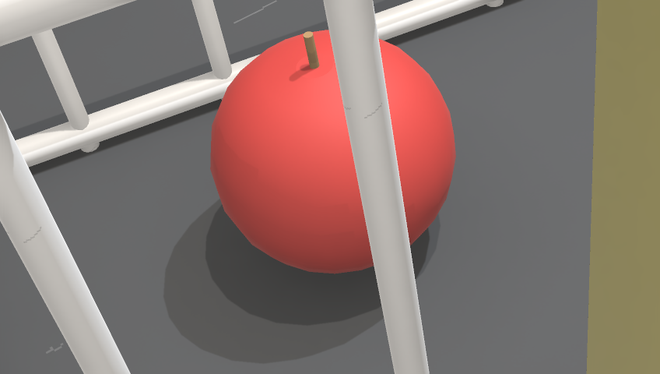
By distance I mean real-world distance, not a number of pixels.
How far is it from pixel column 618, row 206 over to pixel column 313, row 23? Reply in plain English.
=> 24.3 cm
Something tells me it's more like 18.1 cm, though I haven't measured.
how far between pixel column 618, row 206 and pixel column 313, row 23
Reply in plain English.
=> About 24.3 cm.
